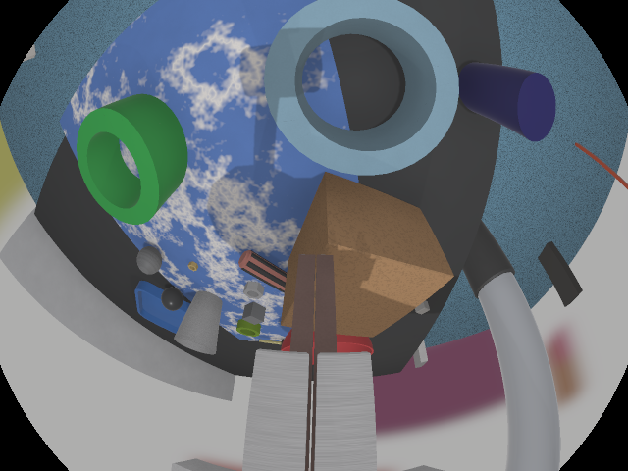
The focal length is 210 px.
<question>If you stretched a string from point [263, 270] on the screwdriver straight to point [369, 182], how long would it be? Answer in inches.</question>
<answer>5.8 in.</answer>
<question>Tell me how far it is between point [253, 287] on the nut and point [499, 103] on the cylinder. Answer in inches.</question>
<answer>12.7 in.</answer>
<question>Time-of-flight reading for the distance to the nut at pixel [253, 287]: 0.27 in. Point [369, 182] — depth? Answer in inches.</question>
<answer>7 in.</answer>
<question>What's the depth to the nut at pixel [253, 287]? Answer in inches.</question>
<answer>That 0.27 in doesn't fit this picture. I'd estimate 11 in.</answer>
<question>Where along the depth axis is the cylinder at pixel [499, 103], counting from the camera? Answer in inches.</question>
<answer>2.9 in.</answer>
